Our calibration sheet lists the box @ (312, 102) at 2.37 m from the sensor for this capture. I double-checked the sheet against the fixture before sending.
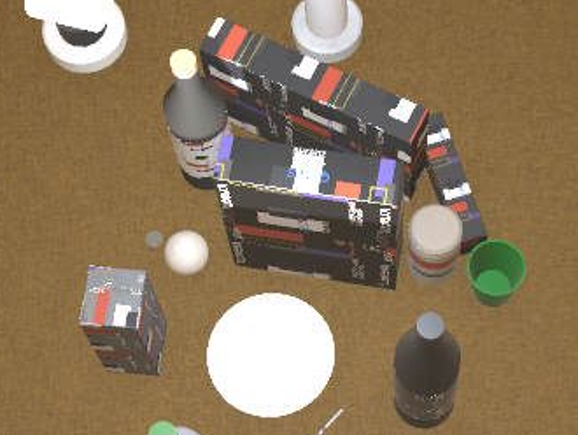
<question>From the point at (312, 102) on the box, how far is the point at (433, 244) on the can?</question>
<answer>I get 0.28 m.</answer>
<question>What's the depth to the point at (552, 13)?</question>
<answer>Depth: 2.66 m.</answer>
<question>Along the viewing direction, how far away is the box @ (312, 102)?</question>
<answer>The camera is 2.37 m from the box @ (312, 102).</answer>
